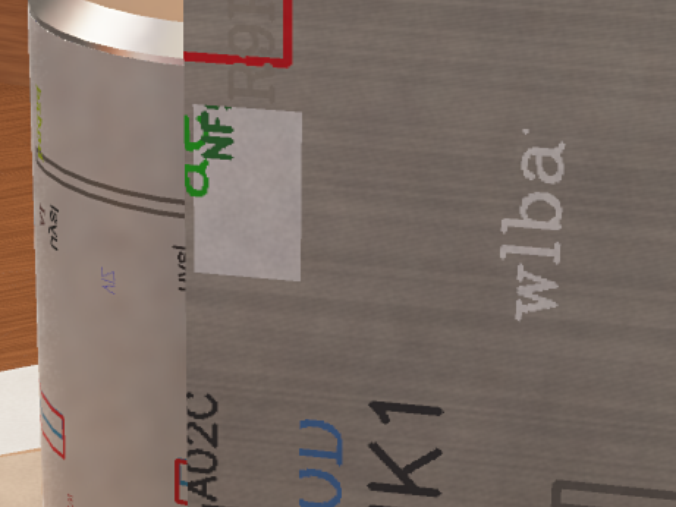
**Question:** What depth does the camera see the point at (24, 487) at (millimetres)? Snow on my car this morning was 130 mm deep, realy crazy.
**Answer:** 494 mm

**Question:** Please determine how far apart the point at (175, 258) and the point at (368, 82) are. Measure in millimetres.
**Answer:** 72 mm

